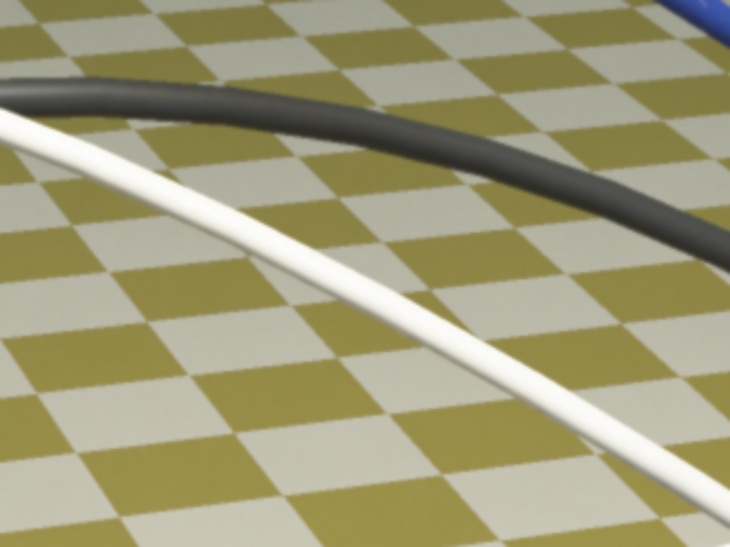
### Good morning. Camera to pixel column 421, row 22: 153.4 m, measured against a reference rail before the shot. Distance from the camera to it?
About 153.4 centimetres, going by the photo. Is 153.4 m a typo?

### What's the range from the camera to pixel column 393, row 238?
127.9 centimetres

